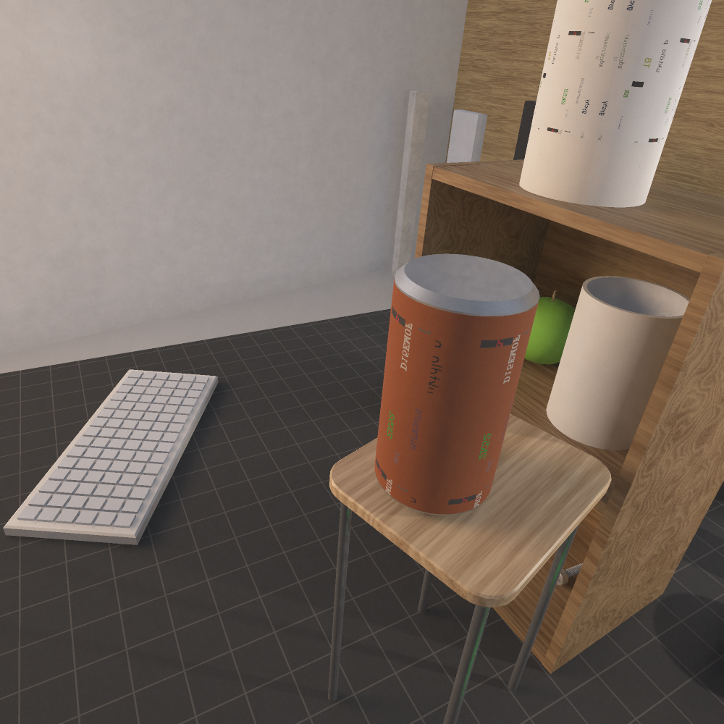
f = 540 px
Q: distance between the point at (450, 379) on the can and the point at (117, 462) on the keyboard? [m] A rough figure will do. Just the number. 0.5
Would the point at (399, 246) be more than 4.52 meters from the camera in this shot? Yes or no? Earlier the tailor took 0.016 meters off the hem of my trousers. no
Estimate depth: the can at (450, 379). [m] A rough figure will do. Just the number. 0.24
